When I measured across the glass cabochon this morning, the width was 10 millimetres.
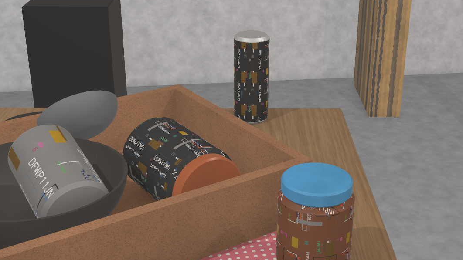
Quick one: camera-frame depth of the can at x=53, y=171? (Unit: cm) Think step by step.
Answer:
Physical span ≈ 7.2 cm
Edges: (20, 187), (83, 153)
Span in the image = √((83 − 20)² + (187 − 153)²) = 72 px
Focal length ≈ 680 px
Depth = focal length × physical span ÷ span in the image = 680 × 7.2 ÷ 72 = 68.0 cm
